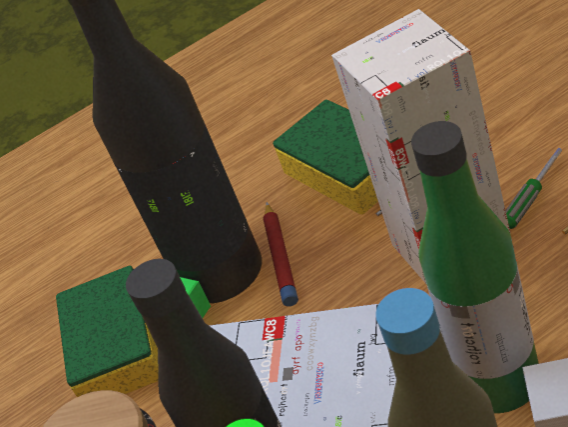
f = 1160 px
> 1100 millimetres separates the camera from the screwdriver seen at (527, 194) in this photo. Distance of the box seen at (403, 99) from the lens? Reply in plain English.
The range from the camera to the box seen at (403, 99) is 922 millimetres.
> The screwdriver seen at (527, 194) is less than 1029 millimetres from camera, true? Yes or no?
no
